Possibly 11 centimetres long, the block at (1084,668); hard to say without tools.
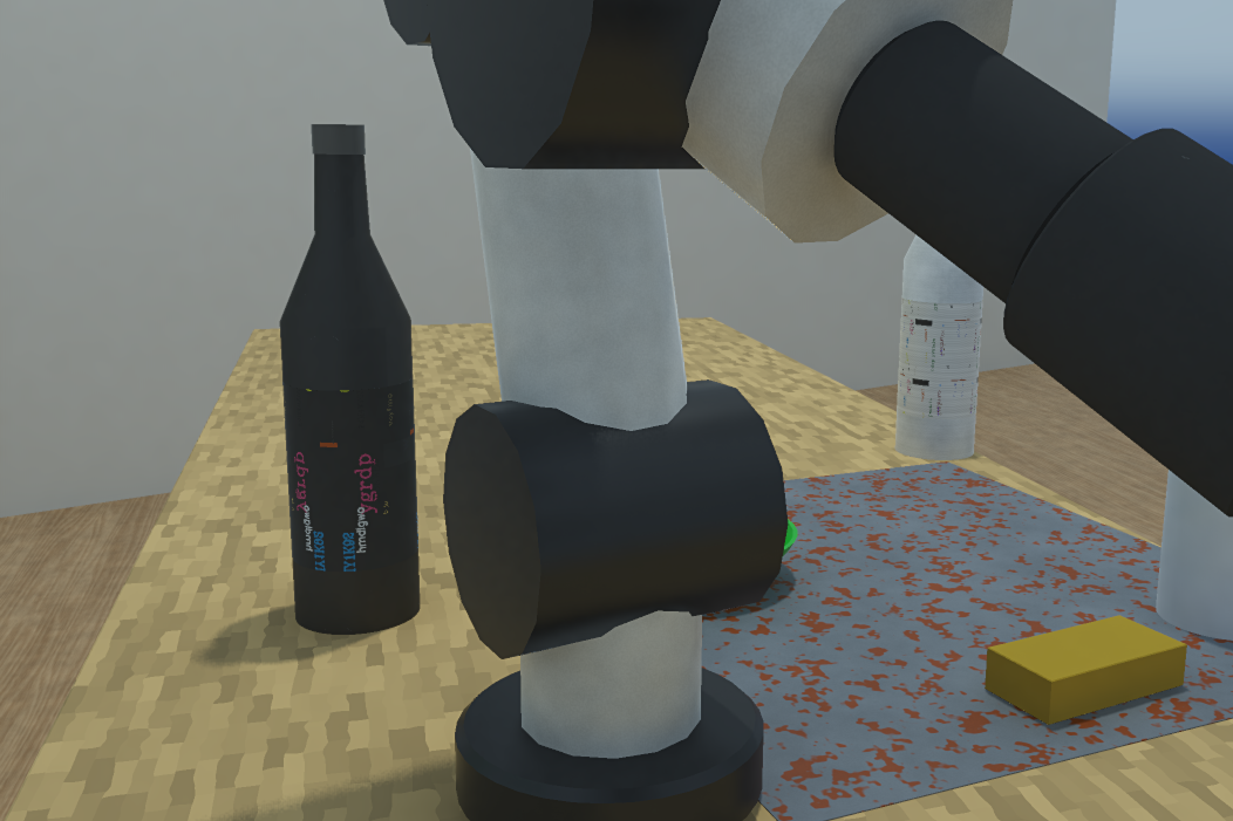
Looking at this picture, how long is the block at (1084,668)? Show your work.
Distance from the camera ≈ 66.7 cm
Edge pixels: (992, 692), (1186, 644)
Apparent size = √((1186 - 992)² + (692 - 644)²) = 200 px
Focal length ≈ 1220 px
True size = distance from the camera · apparent size / focal length = 66.7 · 200 / 1220 = 10.9 cm
